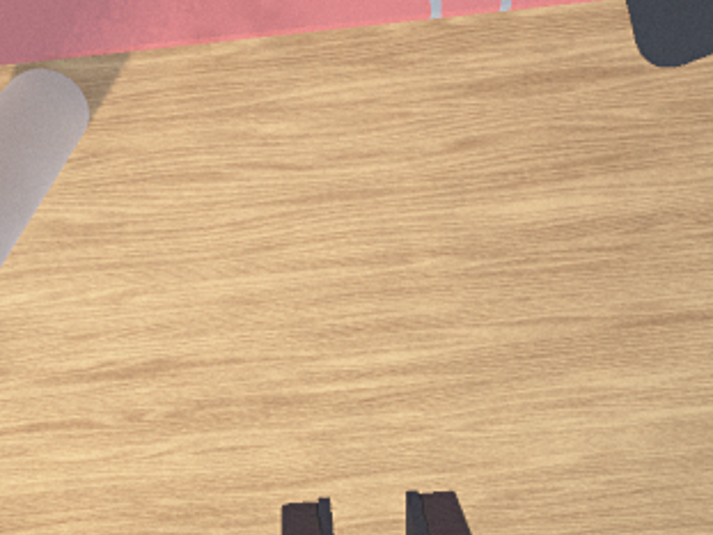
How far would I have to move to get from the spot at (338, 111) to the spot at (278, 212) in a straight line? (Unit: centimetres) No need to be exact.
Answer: 13 cm
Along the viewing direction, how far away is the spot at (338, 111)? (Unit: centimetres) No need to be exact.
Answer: 93 cm
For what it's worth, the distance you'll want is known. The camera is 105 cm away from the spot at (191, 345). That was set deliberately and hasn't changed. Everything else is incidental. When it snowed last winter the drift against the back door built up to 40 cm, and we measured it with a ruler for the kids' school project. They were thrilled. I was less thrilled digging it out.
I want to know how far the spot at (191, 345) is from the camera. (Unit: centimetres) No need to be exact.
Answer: 105 cm
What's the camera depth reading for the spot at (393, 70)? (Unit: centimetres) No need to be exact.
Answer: 91 cm
